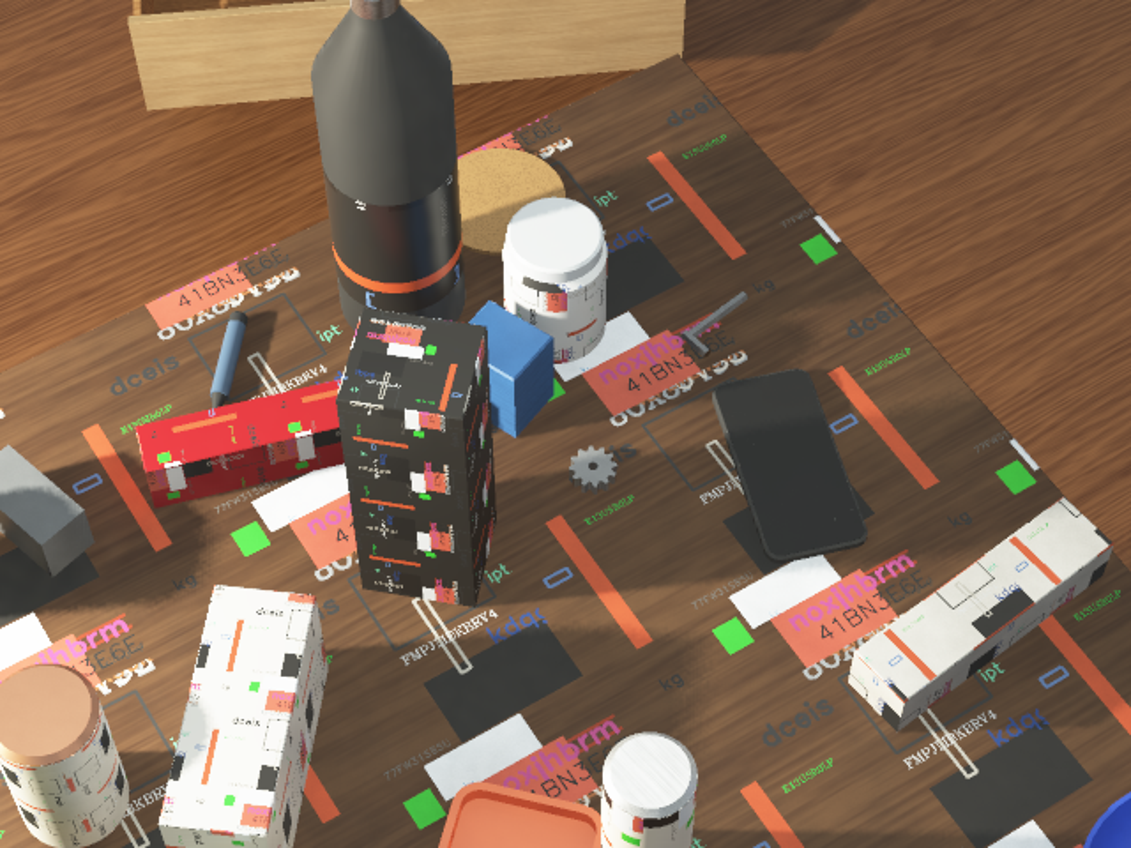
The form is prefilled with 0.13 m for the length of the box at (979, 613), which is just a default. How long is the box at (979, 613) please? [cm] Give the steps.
Distance ≈ 153.1 cm
Endpoints: (866, 699), (1092, 527)
Apparent size = sqrt((1092 - 866)^2 + (699 - 527)^2) = 284 px
Focal length ≈ 2420 px
Actual size = distance * apparent size / focal length = 153.1 * 284 / 2420 = 18.0 cm
